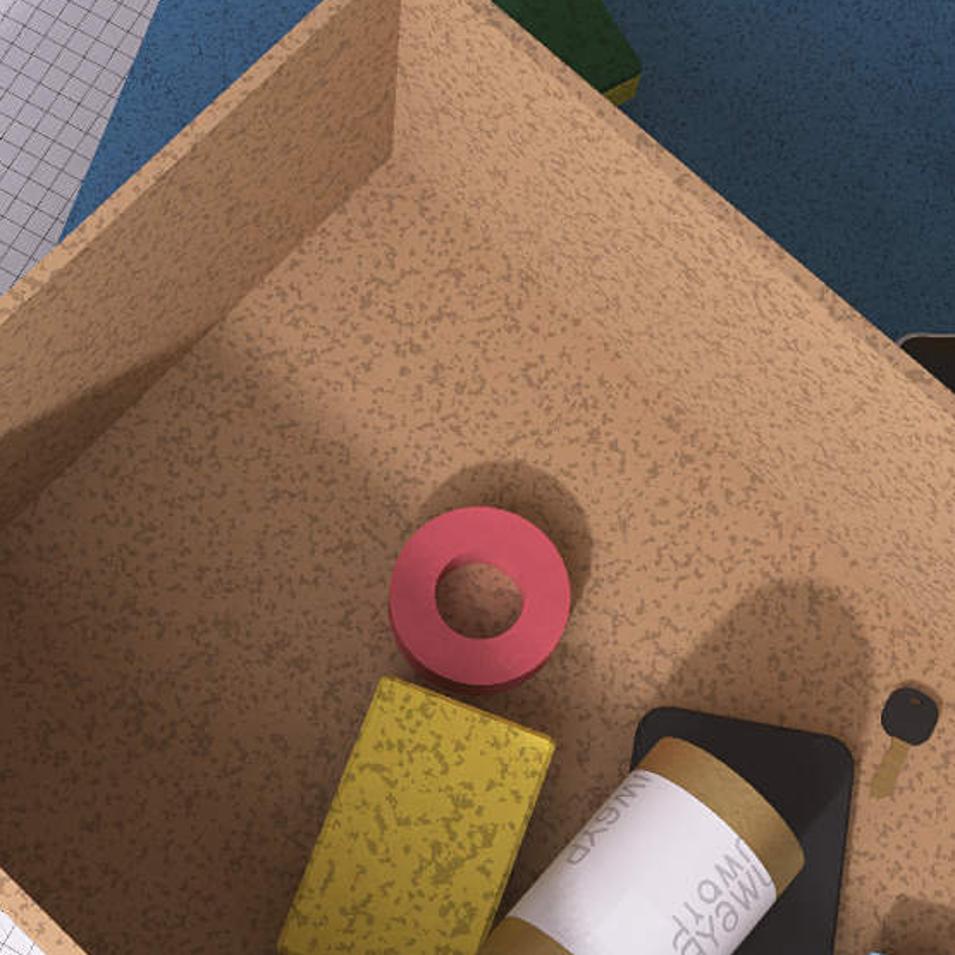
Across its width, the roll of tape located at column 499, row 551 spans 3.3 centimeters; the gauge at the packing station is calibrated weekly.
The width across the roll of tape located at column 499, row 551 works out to 3.3 centimeters.
